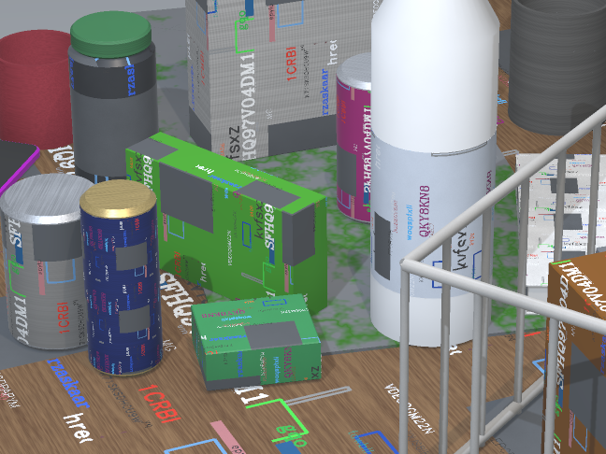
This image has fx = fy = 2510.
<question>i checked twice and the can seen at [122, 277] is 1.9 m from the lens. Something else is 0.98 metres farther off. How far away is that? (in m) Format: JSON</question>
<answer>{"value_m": 2.88}</answer>
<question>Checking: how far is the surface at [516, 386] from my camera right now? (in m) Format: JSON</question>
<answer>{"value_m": 1.88}</answer>
